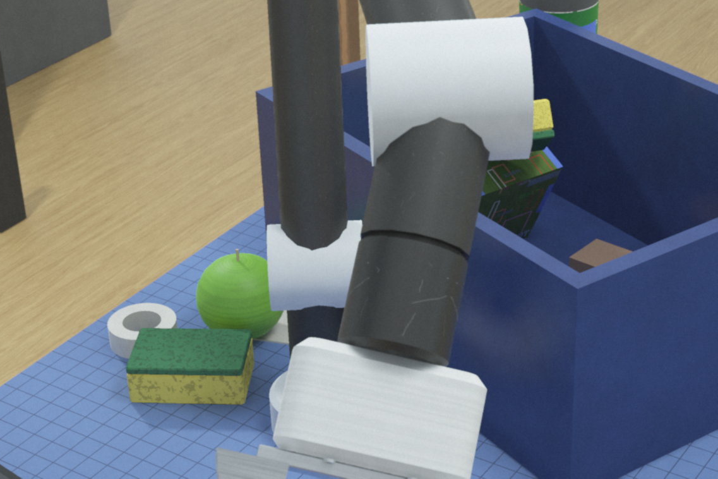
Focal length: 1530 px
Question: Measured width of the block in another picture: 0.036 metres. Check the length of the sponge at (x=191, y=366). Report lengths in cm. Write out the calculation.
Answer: Depth ≈ 117.4 cm
Edges: (127, 364), (252, 367)
Span in the image = √((252 − 127)² + (367 − 364)²) = 125 px
True span = depth × span in the image / focal length = 117.4 × 125 / 1530 = 9.6 cm
